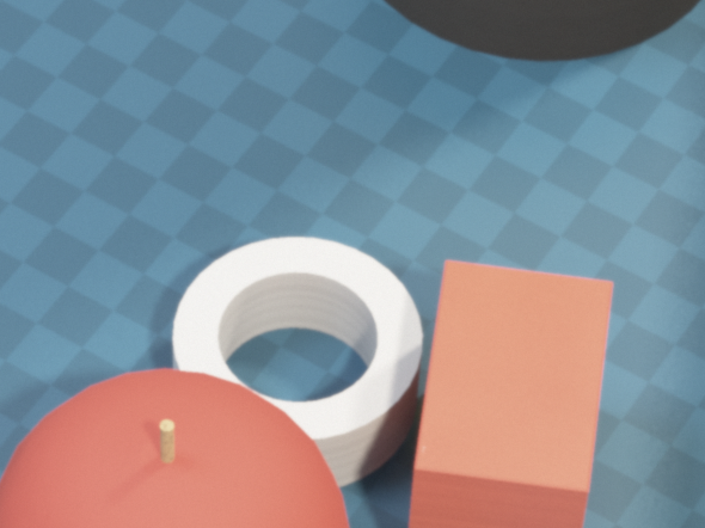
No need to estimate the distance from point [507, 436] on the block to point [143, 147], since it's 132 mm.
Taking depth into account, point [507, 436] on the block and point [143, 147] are 132 mm apart.
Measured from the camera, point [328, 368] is 744 mm away.
